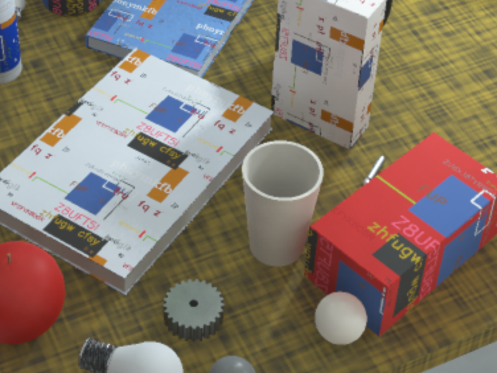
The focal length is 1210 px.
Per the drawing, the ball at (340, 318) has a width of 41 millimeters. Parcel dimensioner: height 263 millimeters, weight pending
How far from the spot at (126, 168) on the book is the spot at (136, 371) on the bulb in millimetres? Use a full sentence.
In the real scene, the spot at (136, 371) on the bulb and the spot at (126, 168) on the book are separated by 237 millimeters, point to point.

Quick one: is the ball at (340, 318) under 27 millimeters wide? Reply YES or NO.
NO

